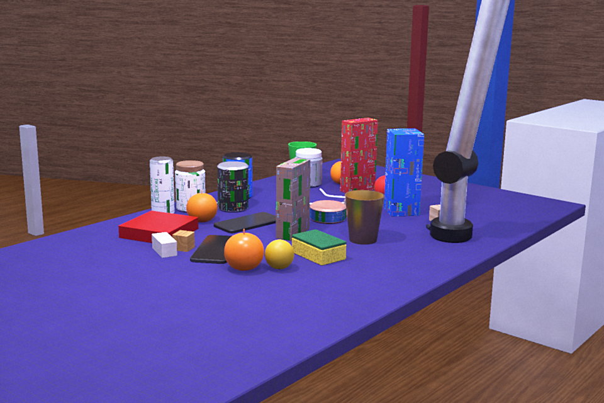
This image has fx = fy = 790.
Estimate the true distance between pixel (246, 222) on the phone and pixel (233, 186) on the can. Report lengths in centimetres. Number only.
12
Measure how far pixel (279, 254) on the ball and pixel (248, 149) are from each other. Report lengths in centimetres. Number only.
382
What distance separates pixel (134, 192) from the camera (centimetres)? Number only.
533
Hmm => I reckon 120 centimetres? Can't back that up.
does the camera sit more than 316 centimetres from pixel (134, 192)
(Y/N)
Y
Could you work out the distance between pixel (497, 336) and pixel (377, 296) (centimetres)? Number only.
200
